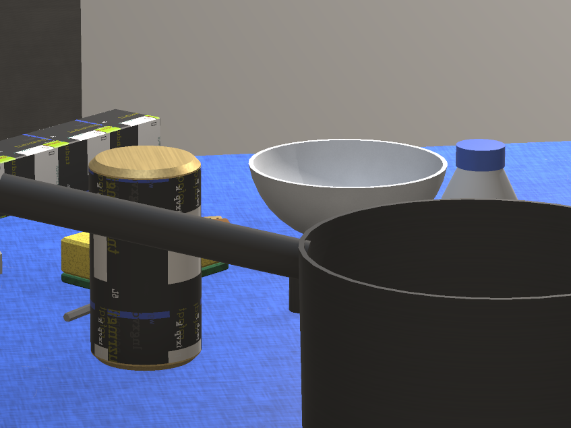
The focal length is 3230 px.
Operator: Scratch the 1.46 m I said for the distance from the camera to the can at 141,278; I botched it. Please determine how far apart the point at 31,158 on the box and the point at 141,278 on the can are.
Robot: 0.38 m.
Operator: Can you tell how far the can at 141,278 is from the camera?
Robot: 1.88 m.
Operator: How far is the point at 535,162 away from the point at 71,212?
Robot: 0.7 m.
